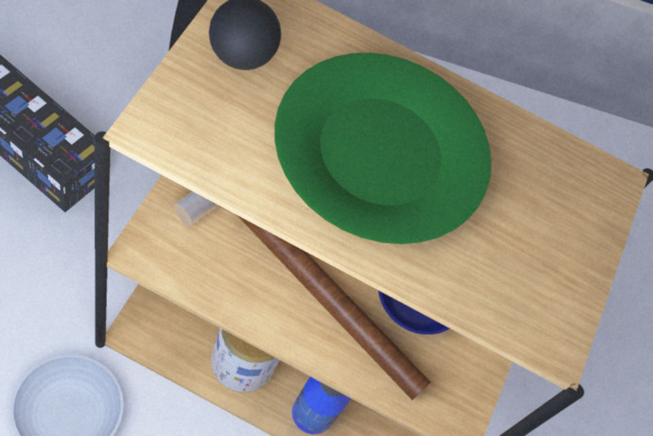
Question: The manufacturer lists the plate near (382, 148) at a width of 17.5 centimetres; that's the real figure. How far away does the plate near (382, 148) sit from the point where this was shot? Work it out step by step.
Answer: True size: about 17.5 cm (your figure)
Endpoints: (279, 105), (486, 191)
Size in the image = sqrt((486 - 279)^2 + (191 - 105)^2) = 224 px
Focal length: about 930 px
Distance from the camera = focal length * true size / size in the image = 930 * 17.5 / 224 = 72.7 cm
